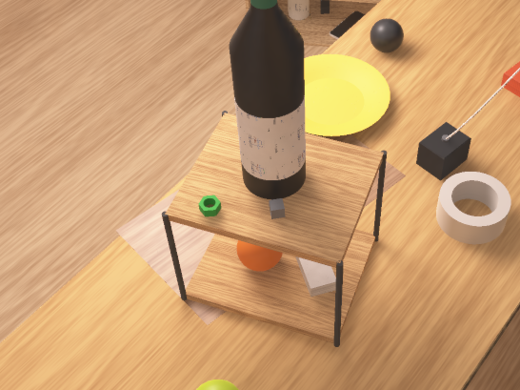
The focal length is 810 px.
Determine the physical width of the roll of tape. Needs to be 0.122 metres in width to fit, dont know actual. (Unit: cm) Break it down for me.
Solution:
Distance from the camera ~ 129.9 cm
Edge pixels: (438, 199), (507, 216)
Apparent size = sqrt((507 - 438)**2 + (216 - 199)**2) = 71 px
Actual size = distance from the camera * apparent size / focal length = 129.9 * 71 / 810 = 11.4 cm
